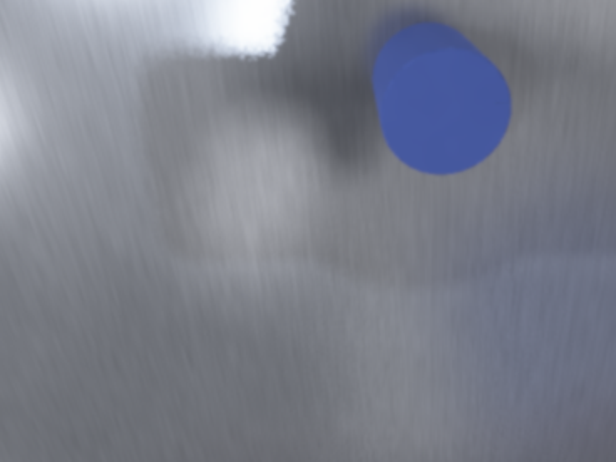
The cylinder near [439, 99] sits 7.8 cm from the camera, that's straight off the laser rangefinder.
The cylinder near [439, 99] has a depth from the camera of 7.8 cm.
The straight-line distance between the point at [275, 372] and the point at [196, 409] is 2.2 cm.
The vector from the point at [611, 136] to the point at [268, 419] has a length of 9.9 cm.
